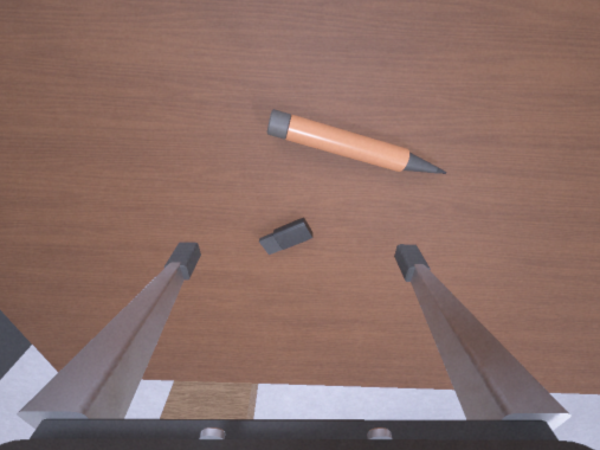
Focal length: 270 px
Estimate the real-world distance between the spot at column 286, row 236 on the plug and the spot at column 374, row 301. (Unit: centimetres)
Around 14.4 centimetres, point to point.
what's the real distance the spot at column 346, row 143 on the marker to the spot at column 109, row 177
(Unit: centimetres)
About 19.9 centimetres, straight-line.
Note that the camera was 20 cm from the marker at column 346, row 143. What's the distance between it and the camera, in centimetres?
Based on your figure, 20 centimetres.
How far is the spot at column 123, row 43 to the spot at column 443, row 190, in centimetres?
27.2 centimetres
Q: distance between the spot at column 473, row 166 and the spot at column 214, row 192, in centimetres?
It comes to 22.8 centimetres.
